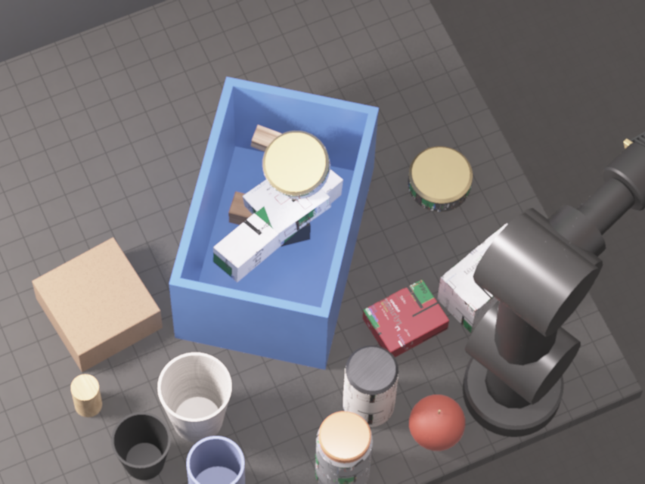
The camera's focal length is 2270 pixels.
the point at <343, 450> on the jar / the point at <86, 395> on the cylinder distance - 1.1 ft
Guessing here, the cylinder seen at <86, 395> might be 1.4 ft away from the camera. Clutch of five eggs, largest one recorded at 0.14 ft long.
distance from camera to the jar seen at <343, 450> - 9 ft
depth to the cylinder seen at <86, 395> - 9.3 ft
